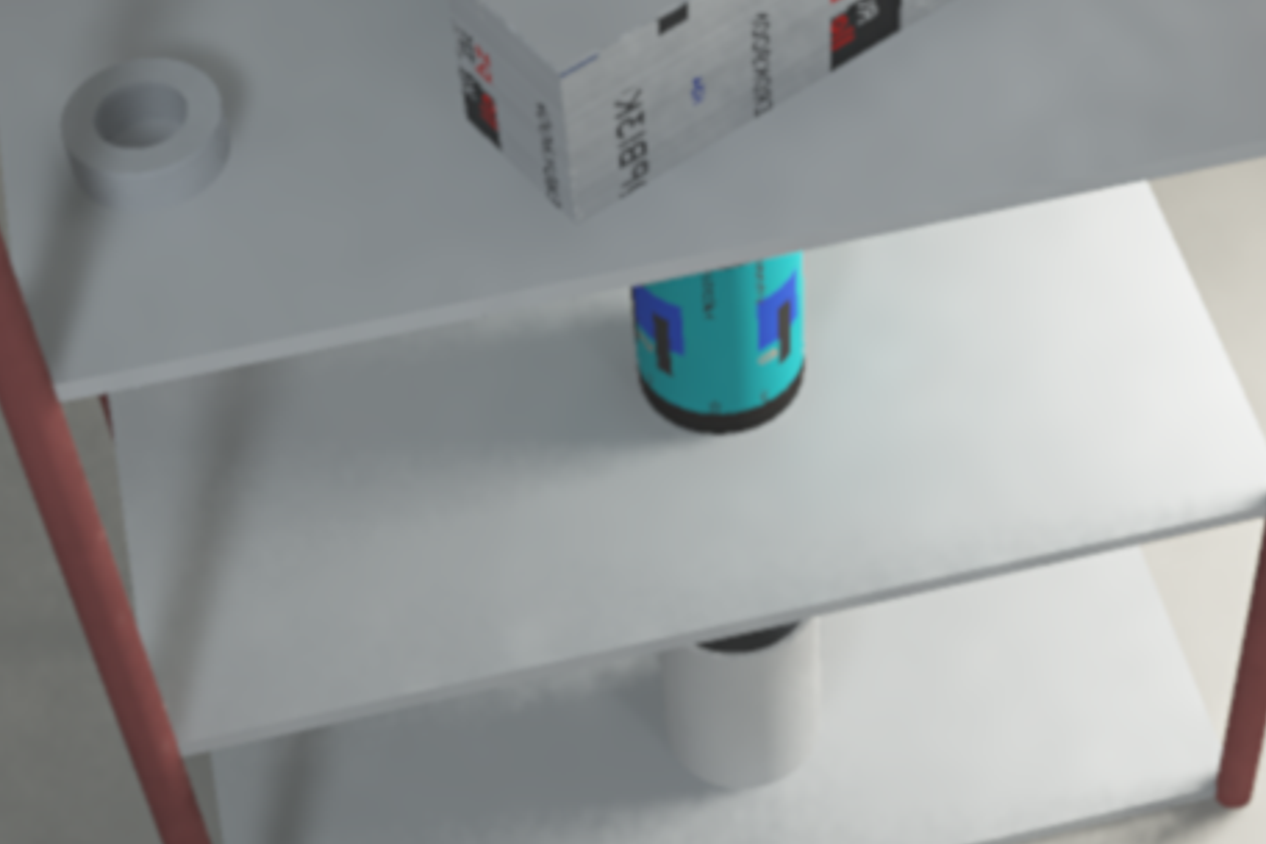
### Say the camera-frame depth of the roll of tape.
roughly 955 millimeters

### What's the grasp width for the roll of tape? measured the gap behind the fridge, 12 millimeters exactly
roughly 53 millimeters

